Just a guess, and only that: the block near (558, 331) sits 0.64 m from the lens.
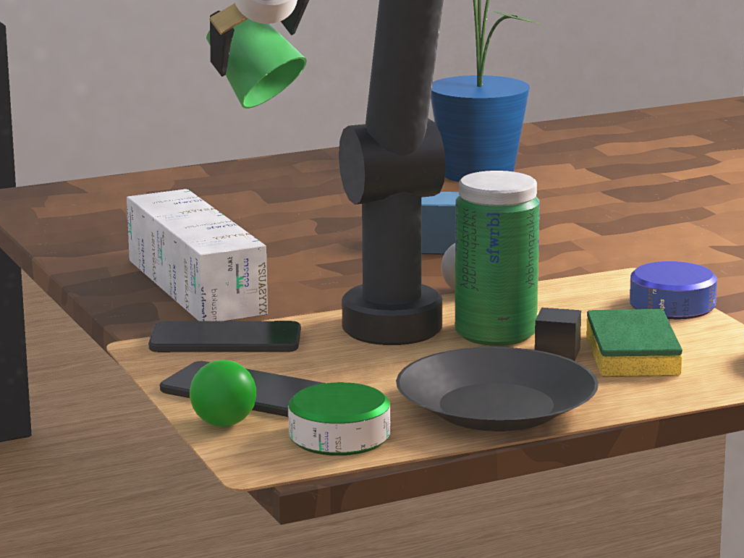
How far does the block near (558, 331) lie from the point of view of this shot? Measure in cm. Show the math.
Actual span ≈ 4.1 cm
Endpoints: (535, 333), (580, 335)
Span in pixels = √((580 − 535)² + (335 − 333)²) = 45 px
Focal length ≈ 2050 px
Depth = focal length × actual span / span in pixels = 2050 × 4.1 / 45 = 186.8 cm
